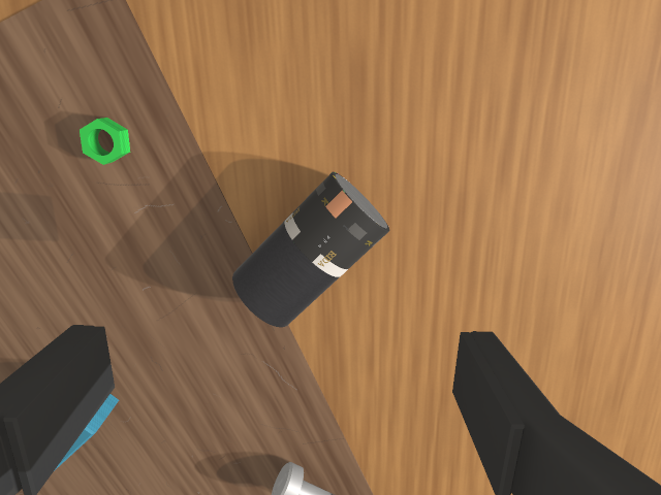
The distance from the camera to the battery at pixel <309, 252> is 6.6 inches.
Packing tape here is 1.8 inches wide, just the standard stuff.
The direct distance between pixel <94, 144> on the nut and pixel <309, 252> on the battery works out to 4 inches.
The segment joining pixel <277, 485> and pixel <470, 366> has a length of 7.2 inches.
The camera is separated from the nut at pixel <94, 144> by 7.3 inches.
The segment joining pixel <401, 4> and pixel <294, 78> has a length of 1.9 inches.
